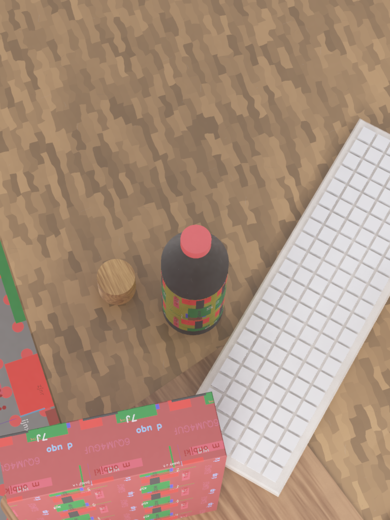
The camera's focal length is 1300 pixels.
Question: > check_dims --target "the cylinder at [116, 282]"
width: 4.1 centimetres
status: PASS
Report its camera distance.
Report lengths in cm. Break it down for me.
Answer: Real size: about 4.1 cm (given)
Edge pixels: (97, 283), (135, 280)
Size in the image = sqrt((135 - 97)^2 + (283 - 280)^2) = 38 px
Distance = focal length * real size / size in the image = 1300 * 4.1 / 38 = 140.3 cm
